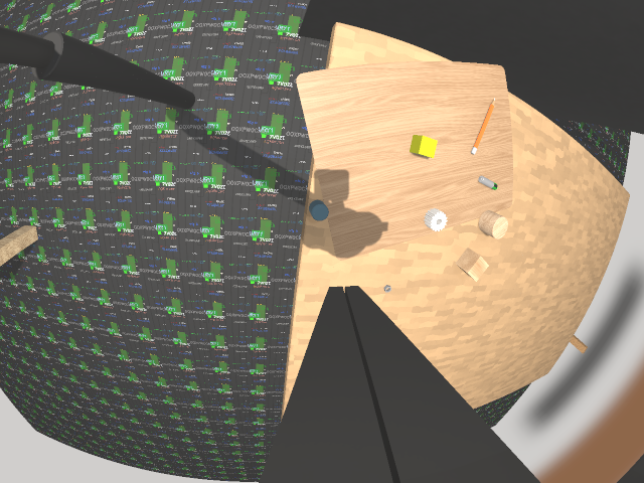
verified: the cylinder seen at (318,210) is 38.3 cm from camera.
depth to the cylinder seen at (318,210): 38.3 cm
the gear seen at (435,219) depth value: 43.4 cm
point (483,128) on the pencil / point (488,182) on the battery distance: 10.5 cm
